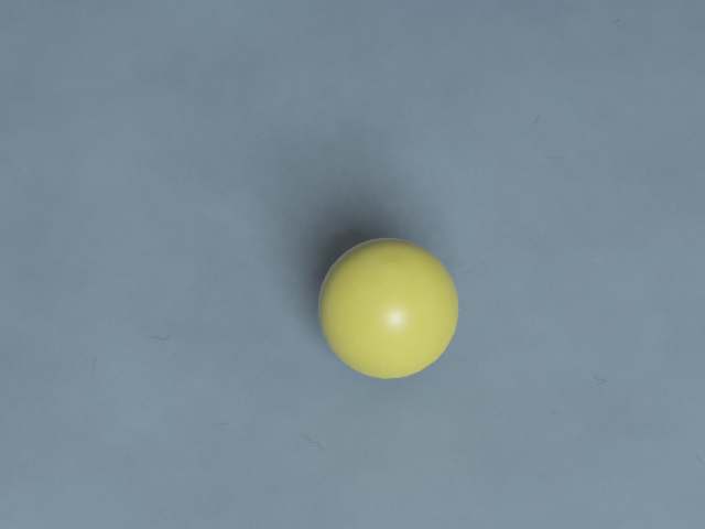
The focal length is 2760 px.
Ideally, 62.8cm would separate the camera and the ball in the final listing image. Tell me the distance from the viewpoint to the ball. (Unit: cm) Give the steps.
True span ≈ 3.9 cm
Opposite edges: (318, 308), (457, 308)
Apparent span = 457 - 318 = 139 px
Depth = focal length * true span / apparent span = 2760 * 3.9 / 139 = 77.4 cm
